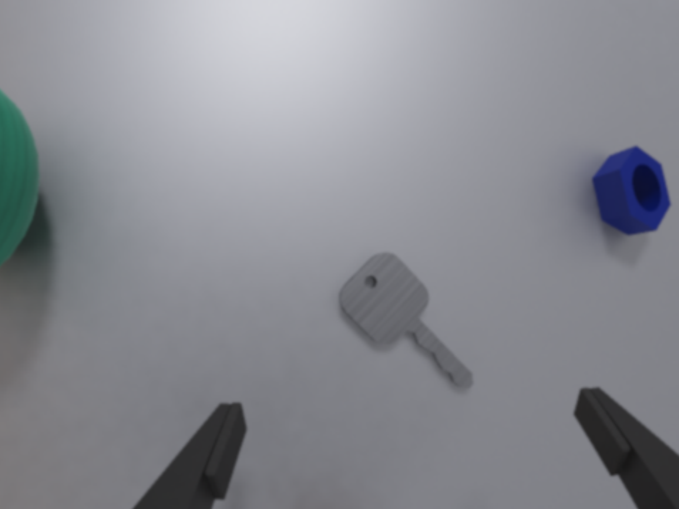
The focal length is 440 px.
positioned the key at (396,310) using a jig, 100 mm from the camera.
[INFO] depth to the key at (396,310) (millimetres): 100
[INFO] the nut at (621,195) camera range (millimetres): 109
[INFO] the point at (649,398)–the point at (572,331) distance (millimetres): 49
